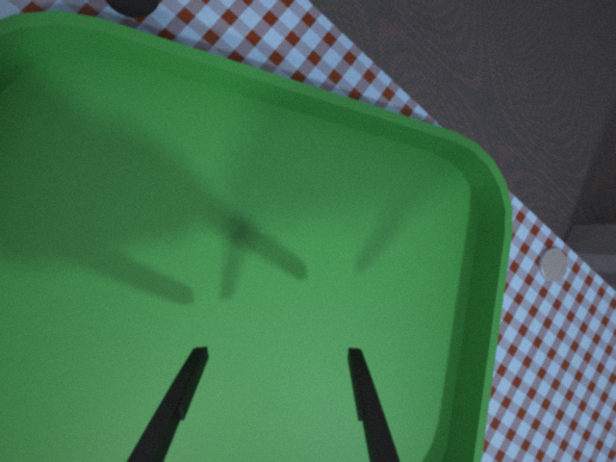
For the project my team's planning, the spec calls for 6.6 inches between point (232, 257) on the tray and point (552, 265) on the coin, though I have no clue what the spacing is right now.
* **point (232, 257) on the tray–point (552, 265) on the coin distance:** 9.1 inches.
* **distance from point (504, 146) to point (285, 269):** 50.8 inches.
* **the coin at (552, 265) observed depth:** 8.1 inches.
